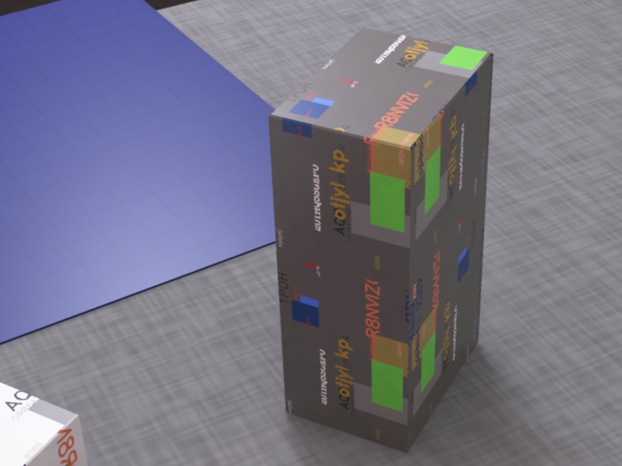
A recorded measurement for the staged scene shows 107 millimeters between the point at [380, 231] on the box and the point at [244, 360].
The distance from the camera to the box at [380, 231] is 377 millimeters.
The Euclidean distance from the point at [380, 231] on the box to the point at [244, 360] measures 107 millimeters.
